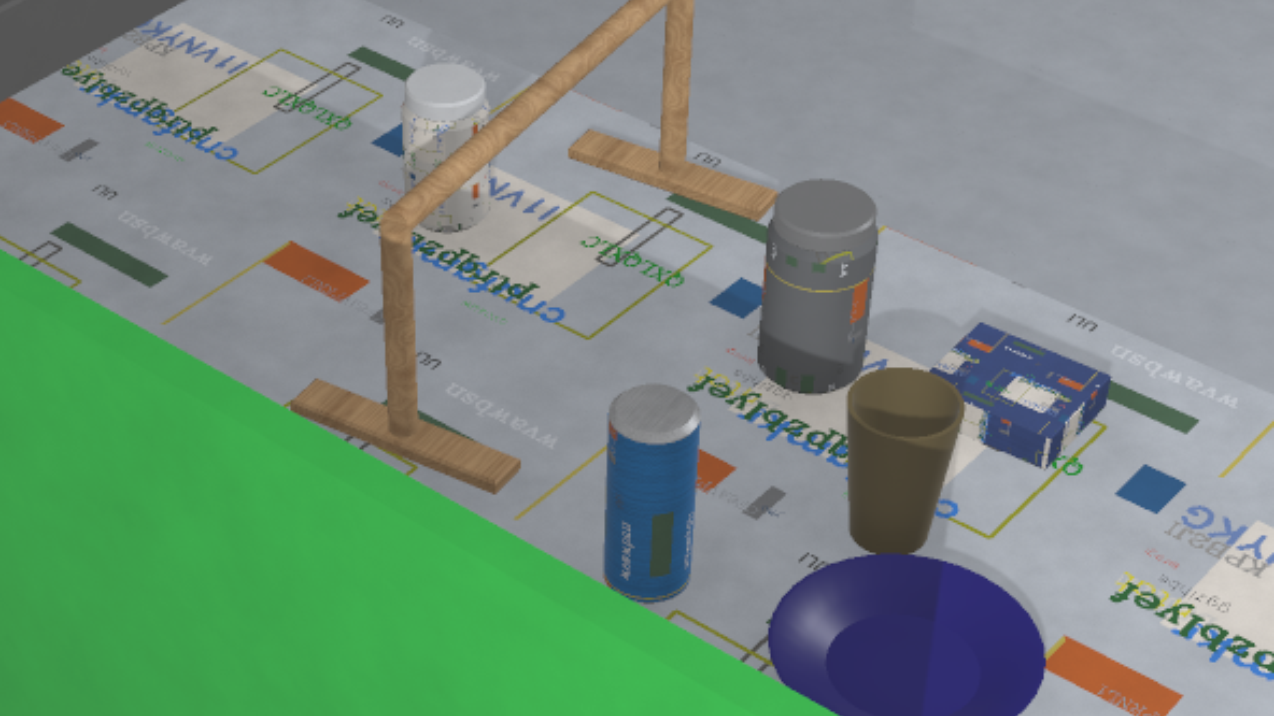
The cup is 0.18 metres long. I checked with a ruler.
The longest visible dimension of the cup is 0.18 metres.
